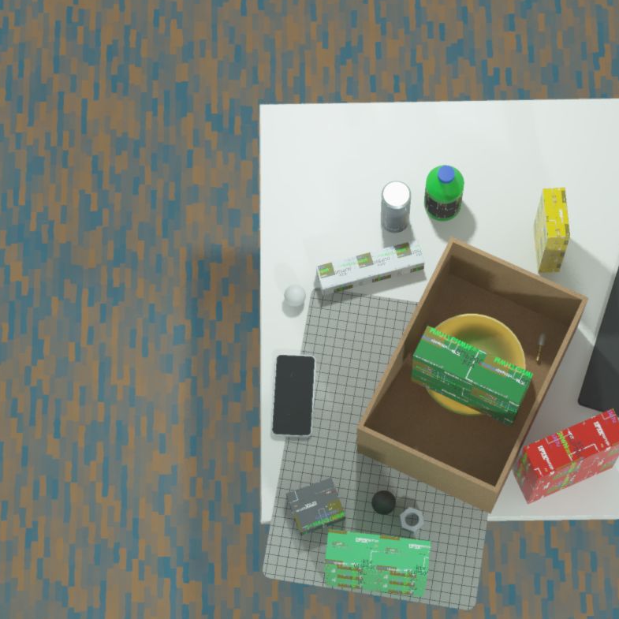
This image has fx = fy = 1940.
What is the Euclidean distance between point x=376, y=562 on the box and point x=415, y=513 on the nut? 0.23 meters.
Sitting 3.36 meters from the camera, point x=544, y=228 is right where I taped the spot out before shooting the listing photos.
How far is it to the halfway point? 1.68 meters.
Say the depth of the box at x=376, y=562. 3.14 meters.
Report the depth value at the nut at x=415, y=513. 3.35 meters.
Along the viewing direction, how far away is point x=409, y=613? 4.01 meters.
